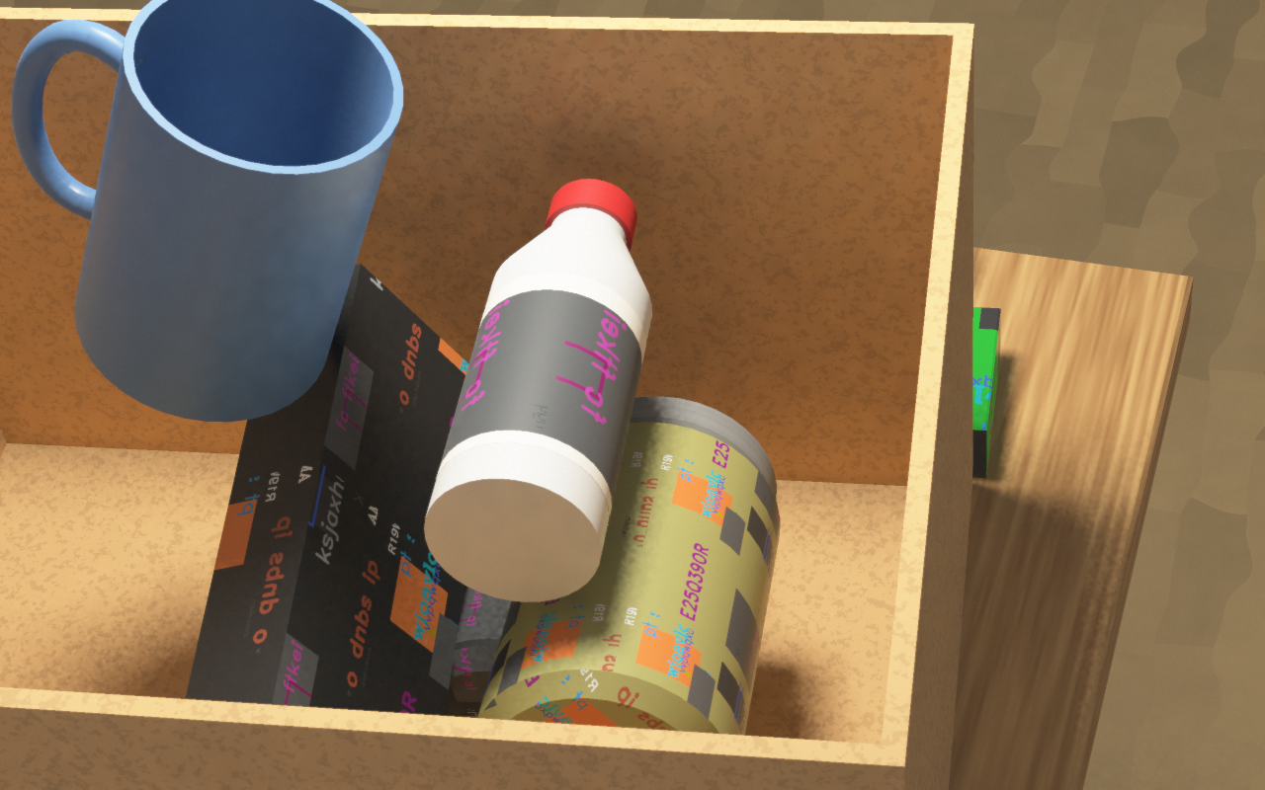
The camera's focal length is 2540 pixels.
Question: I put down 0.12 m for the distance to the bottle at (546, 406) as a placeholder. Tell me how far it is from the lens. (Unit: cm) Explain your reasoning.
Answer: True size ≈ 5.2 cm
Endpoints: (468, 371), (632, 407)
Apparent size = √((632 - 468)² + (407 - 371)²) = 168 px
Depth = focal length · true size / apparent size = 2540 · 5.2 / 168 = 78.6 cm
